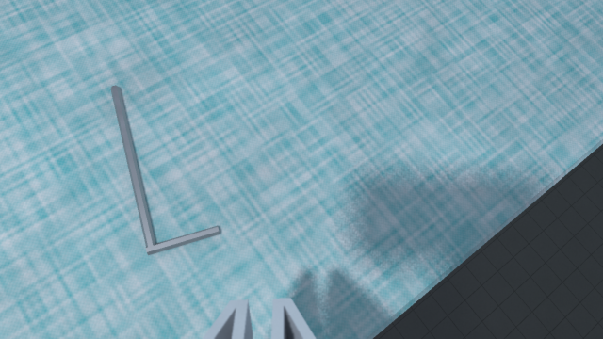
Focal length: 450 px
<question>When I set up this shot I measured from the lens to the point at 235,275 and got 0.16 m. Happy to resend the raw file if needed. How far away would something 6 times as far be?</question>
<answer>0.96 m</answer>
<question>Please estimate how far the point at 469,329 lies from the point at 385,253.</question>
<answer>0.9 m</answer>
